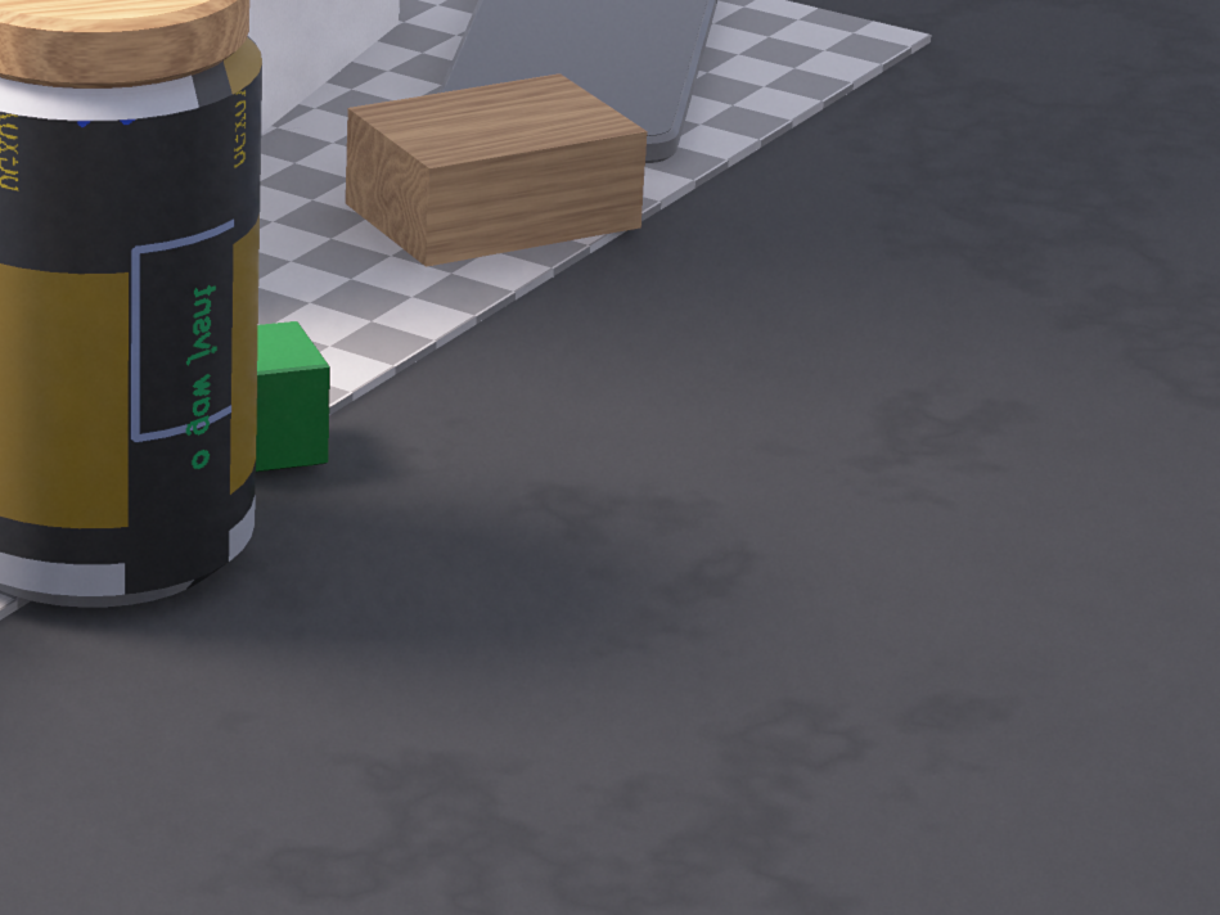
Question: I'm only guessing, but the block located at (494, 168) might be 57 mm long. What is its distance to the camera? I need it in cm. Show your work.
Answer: True size ≈ 8.1 cm
Endpoints: (346, 193), (645, 145)
Size in the image = √((645 − 346)² + (193 − 145)²) = 303 px
Focal length ≈ 3960 px
Depth = focal length × true size ÷ size in the image = 3960 × 8.1 ÷ 303 = 105.9 cm
